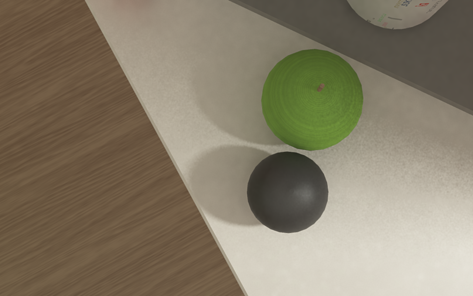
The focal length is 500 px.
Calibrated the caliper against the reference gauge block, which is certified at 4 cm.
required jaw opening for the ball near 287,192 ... 5 cm
